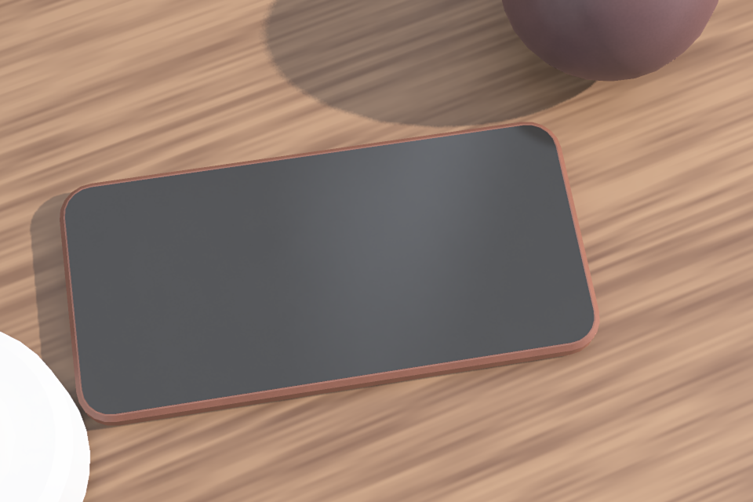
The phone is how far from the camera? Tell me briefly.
Estimated at 42.5 cm.
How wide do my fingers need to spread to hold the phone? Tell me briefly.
Approximately 7.7 cm.
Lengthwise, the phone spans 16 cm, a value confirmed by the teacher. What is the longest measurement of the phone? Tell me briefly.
According to the information above, 16 cm.
